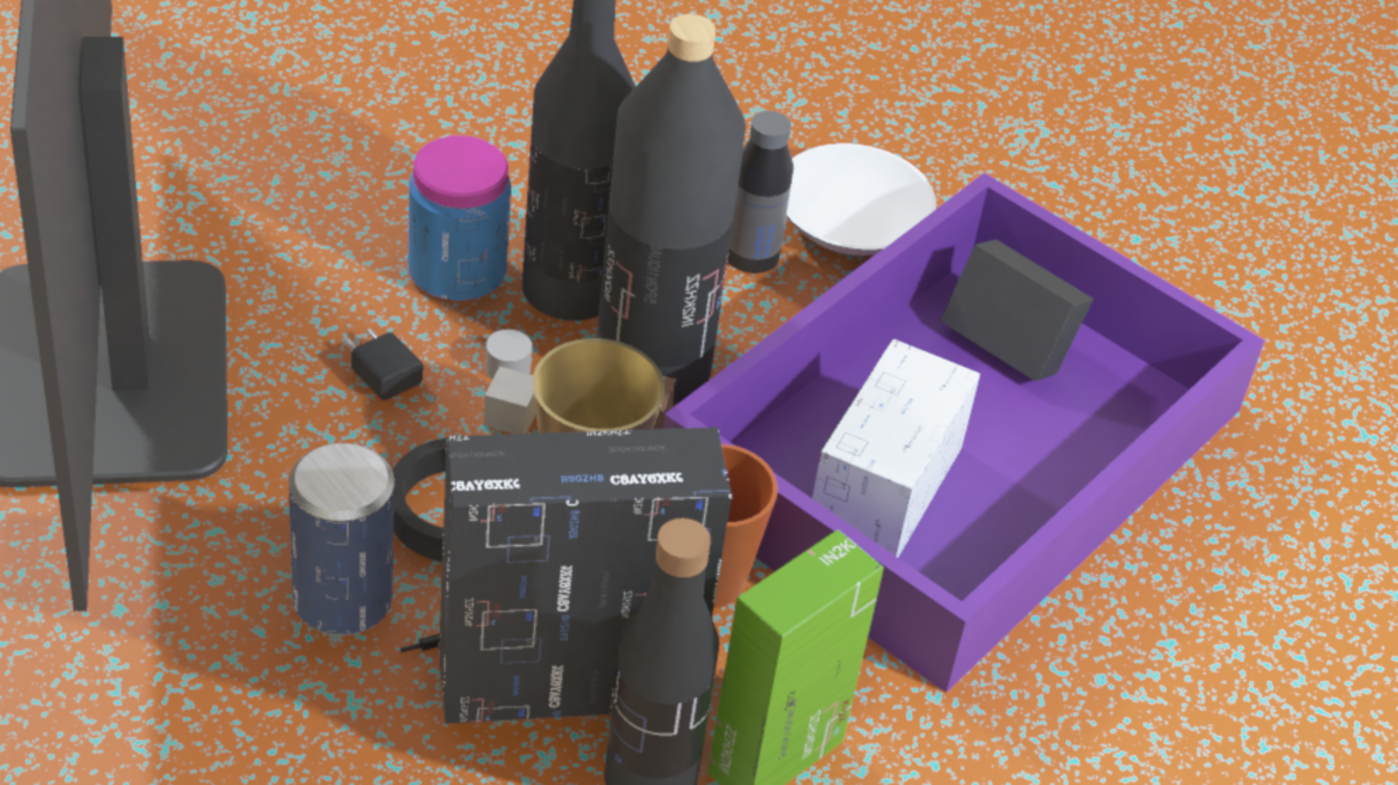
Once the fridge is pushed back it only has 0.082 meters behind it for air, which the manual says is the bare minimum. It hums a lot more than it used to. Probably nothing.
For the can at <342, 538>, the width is 0.06 meters.
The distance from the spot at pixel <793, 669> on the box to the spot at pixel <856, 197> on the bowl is 0.61 meters.
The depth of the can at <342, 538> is 1.52 meters.
